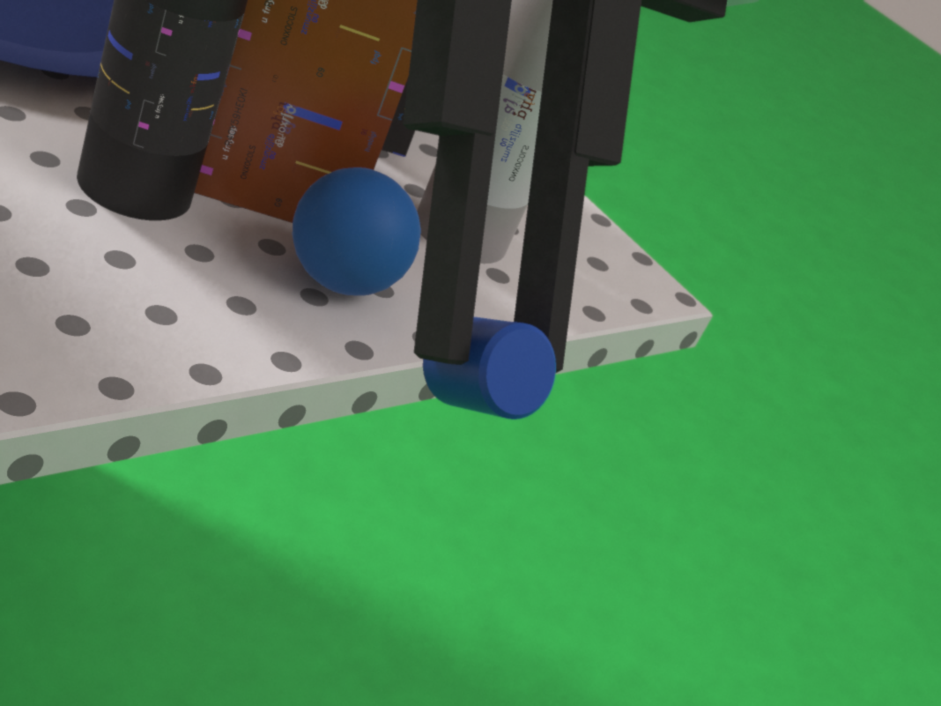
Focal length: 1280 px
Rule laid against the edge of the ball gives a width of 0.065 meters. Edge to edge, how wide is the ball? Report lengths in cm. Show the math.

Actual size ≈ 6.5 cm (as stated)
Answer: 6.5 cm
